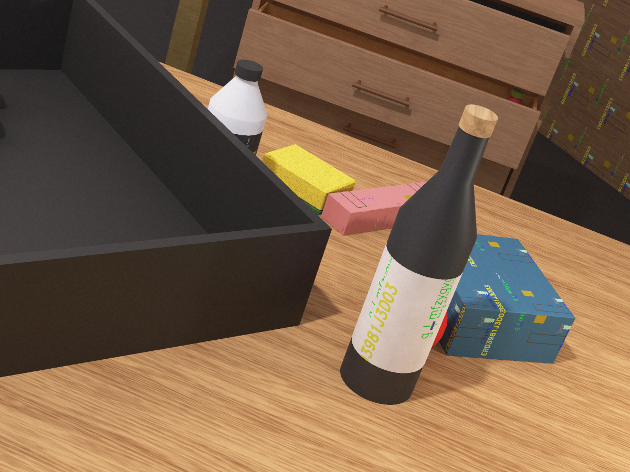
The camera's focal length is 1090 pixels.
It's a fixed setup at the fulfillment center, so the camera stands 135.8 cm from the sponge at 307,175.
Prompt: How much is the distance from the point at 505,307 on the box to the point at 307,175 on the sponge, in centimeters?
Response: I get 32.9 cm.

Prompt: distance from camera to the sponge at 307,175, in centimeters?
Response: 135.8 cm, going by the figure you gave.

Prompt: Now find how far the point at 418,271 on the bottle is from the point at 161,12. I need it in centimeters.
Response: I get 335.8 cm.

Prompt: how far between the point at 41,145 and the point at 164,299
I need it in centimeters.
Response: It comes to 39.2 cm.

